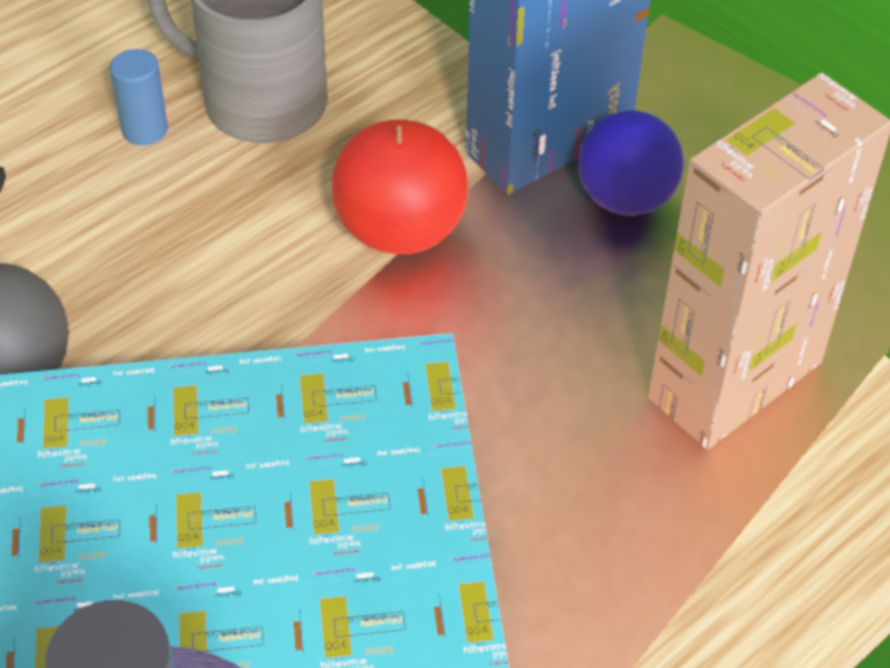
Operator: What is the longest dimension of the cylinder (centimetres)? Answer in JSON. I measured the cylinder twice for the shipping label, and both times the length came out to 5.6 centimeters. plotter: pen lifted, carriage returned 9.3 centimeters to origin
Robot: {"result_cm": 5.6}
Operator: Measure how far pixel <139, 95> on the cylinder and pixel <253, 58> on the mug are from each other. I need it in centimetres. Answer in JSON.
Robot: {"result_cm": 6.9}
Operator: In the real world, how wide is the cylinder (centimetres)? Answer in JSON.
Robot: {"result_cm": 2.7}
